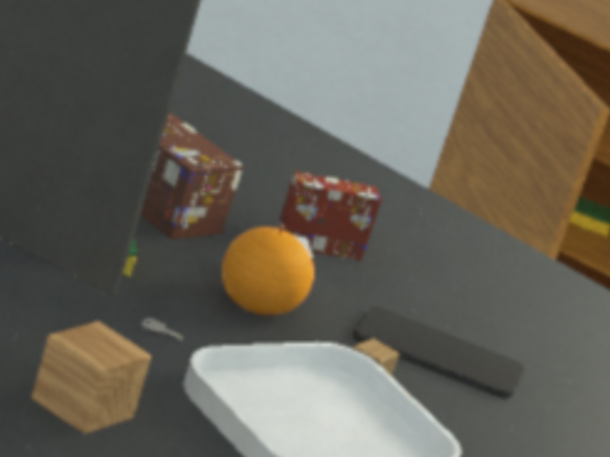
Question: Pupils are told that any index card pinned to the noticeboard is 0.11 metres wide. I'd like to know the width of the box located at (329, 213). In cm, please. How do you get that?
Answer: Depth ≈ 242.9 cm
Endpoints: (284, 200), (372, 228)
Span in pixels = √((372 − 284)² + (228 − 200)²) = 92 px
Focal length ≈ 2460 px
Actual span = depth × span in pixels ÷ focal length = 242.9 × 92 ÷ 2460 = 9.1 cm
